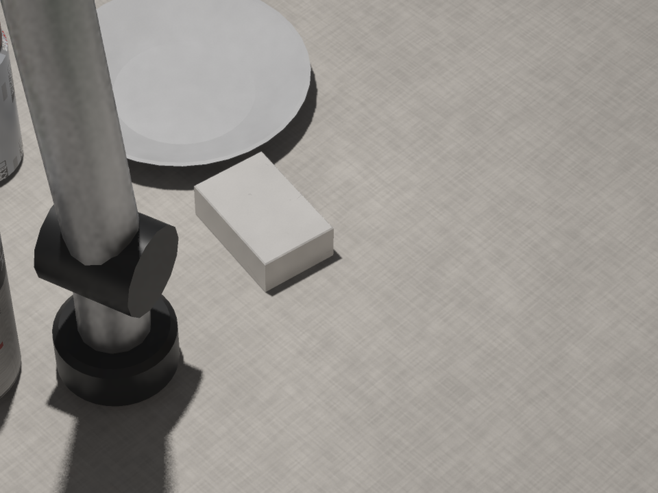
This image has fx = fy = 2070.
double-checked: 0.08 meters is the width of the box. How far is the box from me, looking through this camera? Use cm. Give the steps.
Real span = 8.0 cm (given)
Endpoints: (229, 251), (297, 190)
Span in the image = √((297 - 229)² + (251 - 190)²) = 91 px
Distance = focal length · real span / span in the image = 2070 · 8.0 / 91 = 182.0 cm
